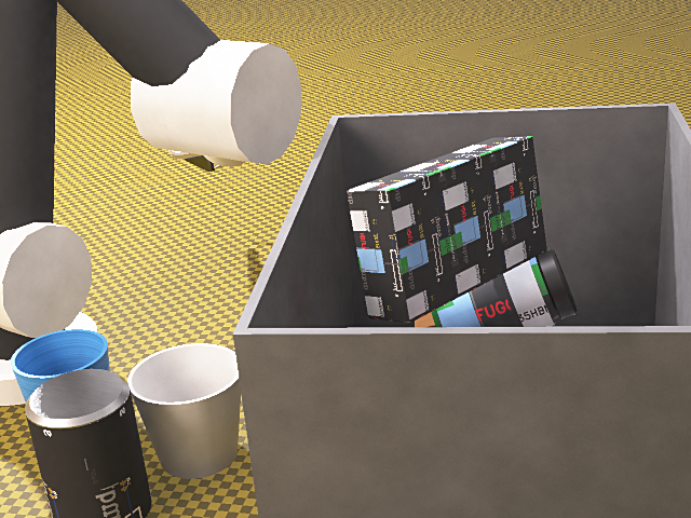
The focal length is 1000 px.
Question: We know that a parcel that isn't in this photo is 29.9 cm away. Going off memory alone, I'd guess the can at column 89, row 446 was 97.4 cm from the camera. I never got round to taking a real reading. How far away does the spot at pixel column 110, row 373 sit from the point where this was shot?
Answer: Looks like 73.9 cm.

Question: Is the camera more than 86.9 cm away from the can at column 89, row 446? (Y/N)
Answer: N.

